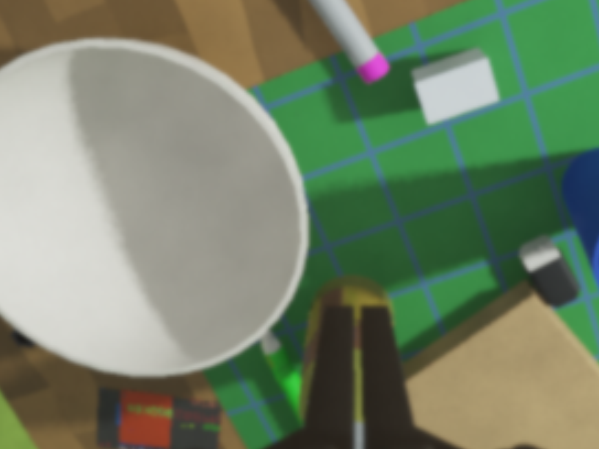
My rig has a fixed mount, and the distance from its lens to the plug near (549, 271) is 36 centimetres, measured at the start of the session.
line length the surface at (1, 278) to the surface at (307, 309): 15.4 centimetres
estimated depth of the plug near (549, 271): 36 centimetres
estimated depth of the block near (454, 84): 31.4 centimetres
